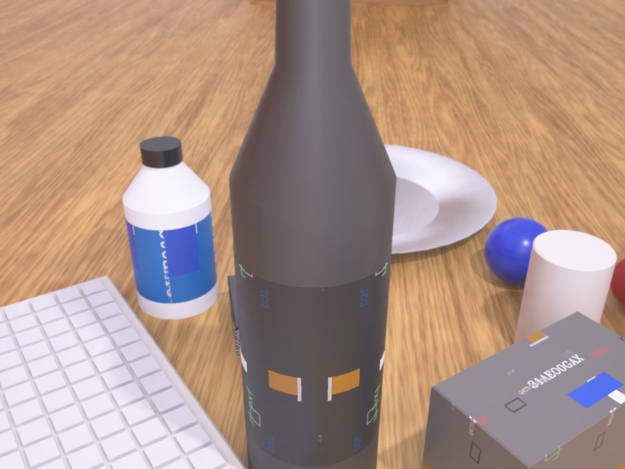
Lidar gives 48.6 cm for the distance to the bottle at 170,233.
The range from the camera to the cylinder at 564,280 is 43.1 cm.
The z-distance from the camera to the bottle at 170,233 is 48.6 cm.
